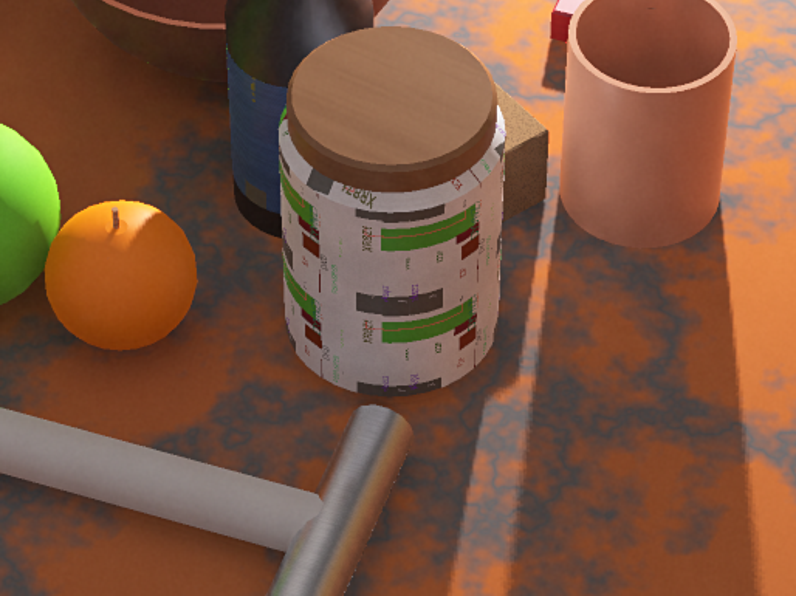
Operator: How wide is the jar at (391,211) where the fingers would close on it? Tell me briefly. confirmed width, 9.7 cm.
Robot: Width-wise, the jar at (391,211) comes in at 9.7 cm.
